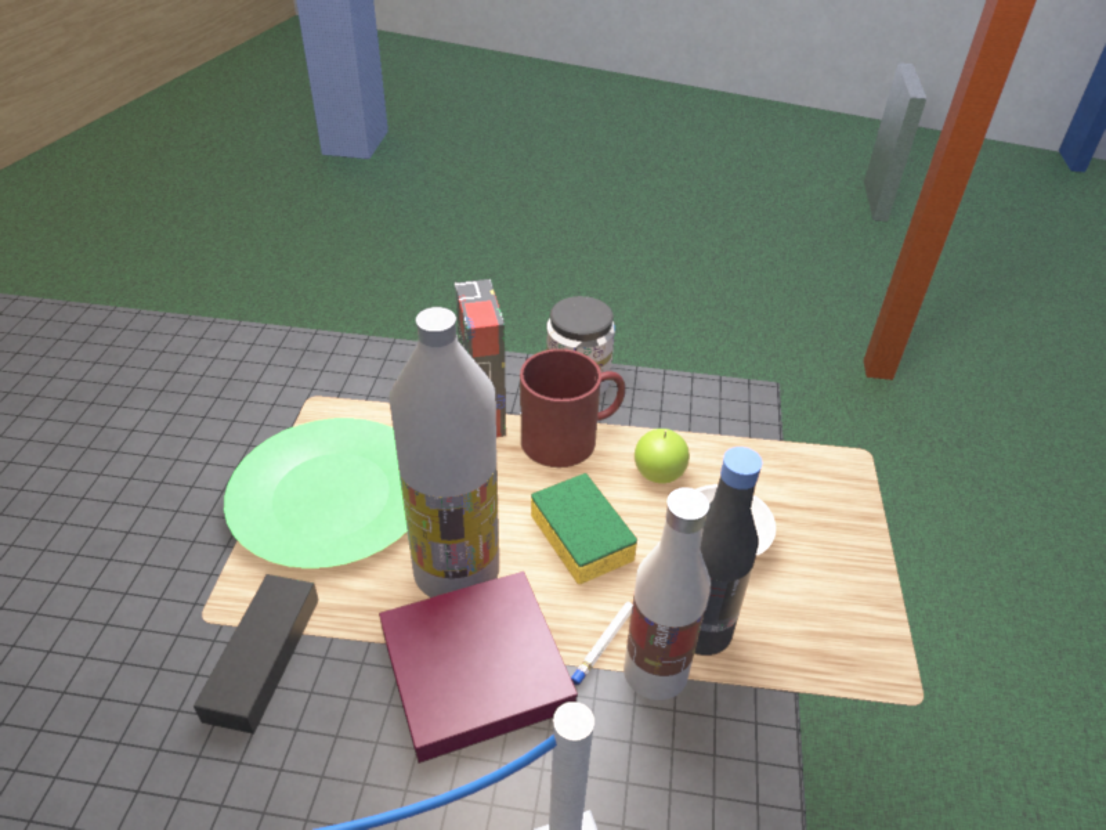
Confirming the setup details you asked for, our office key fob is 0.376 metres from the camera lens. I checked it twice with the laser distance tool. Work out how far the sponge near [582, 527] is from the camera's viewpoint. roughly 0.88 metres
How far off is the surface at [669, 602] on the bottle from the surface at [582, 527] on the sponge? roughly 0.208 metres
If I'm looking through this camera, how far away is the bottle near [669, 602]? roughly 0.685 metres
